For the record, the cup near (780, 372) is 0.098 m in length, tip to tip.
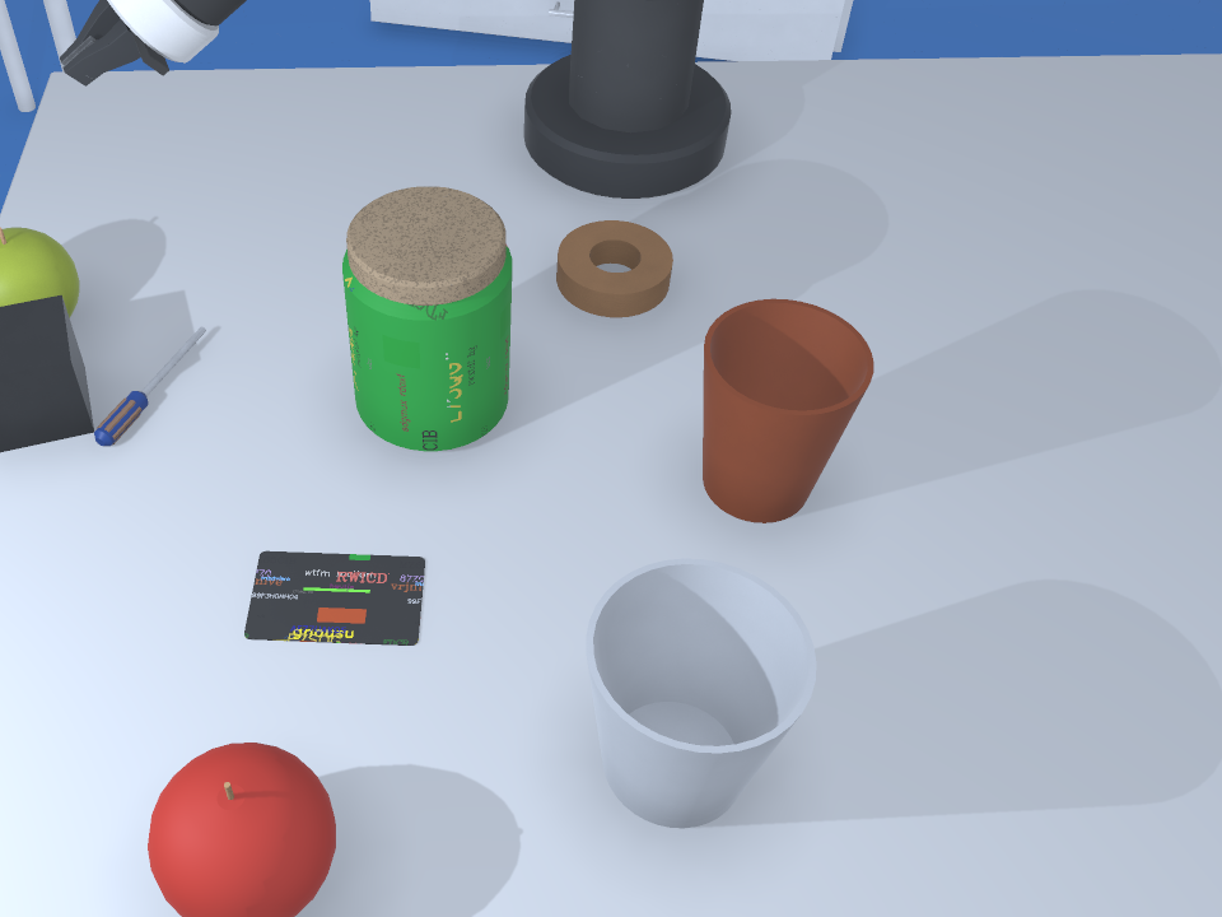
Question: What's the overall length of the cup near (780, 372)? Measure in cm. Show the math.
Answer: Real span = 9.8 cm (from the question)
Answer: 9.8 cm
